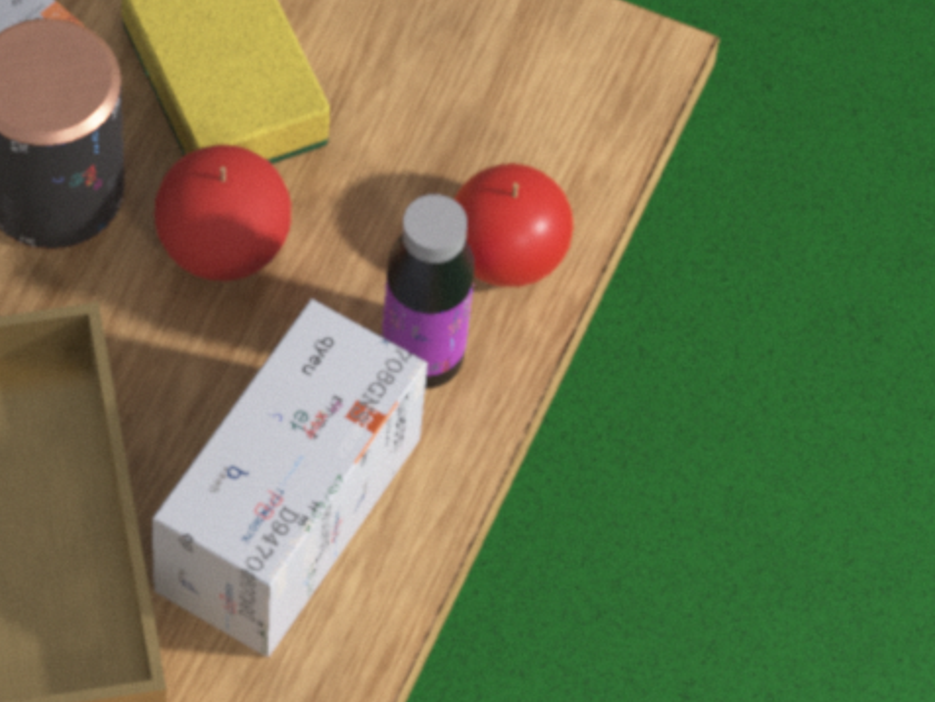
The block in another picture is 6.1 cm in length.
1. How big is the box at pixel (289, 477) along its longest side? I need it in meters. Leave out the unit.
0.16
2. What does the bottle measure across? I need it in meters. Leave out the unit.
0.04
